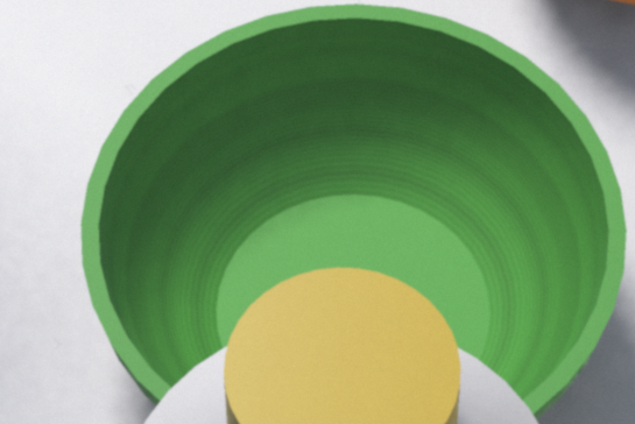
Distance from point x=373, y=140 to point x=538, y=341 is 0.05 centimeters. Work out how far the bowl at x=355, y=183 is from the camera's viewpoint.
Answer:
Roughly 56.6 centimeters.
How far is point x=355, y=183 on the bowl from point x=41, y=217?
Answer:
~5.7 centimeters
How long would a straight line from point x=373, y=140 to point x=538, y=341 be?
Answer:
0.05 centimeters can't be right. It looks like about 5.1 centimeters.
